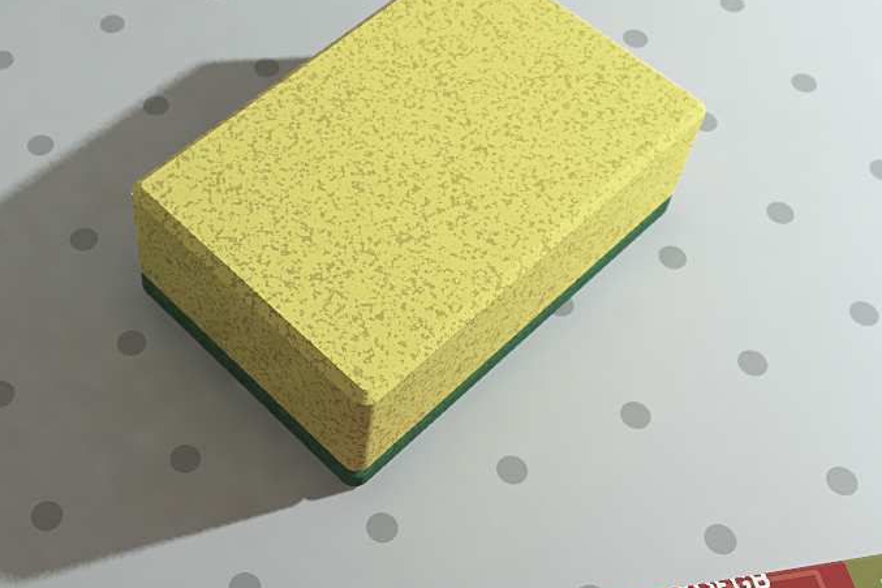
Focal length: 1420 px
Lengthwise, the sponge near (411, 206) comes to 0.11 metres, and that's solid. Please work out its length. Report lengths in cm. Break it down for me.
Physical span ≈ 11.0 cm (your figure)
Answer: 11.0 cm
